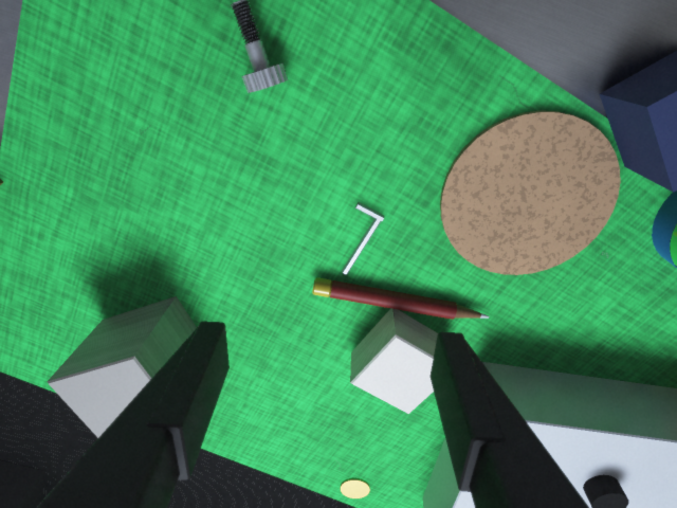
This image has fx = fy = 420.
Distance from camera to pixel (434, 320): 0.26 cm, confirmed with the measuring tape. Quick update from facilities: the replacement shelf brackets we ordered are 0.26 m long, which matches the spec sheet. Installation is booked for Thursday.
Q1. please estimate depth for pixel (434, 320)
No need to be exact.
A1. I think there's been a mix-up: it looks like 0.26 m, not 0.26 cm.

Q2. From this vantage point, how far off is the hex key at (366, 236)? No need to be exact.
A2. 0.23 m, roughly.

